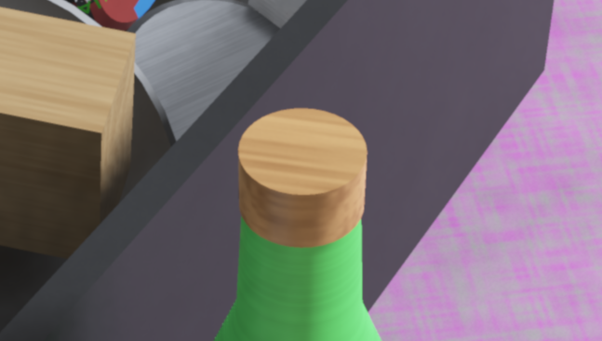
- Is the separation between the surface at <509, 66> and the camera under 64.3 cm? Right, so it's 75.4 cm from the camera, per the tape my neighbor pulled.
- No
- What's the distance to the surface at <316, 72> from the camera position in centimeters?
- 56.1 cm
